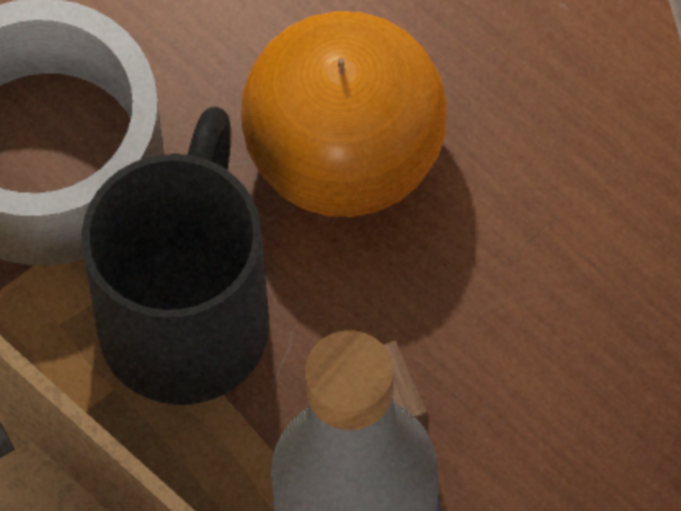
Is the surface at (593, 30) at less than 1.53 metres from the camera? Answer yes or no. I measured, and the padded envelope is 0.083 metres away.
No
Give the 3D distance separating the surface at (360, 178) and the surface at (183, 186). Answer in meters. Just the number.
0.07
